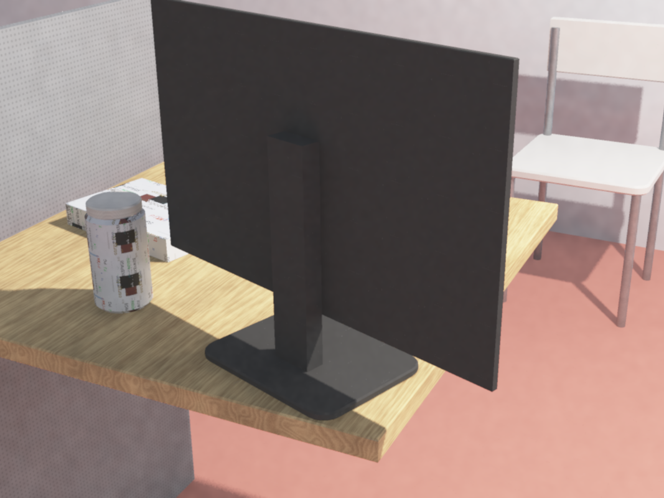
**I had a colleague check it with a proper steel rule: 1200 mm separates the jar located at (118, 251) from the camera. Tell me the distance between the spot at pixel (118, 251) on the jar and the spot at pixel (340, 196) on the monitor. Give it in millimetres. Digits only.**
348

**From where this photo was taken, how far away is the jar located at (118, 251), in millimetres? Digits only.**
1200

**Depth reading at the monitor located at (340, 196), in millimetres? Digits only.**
996

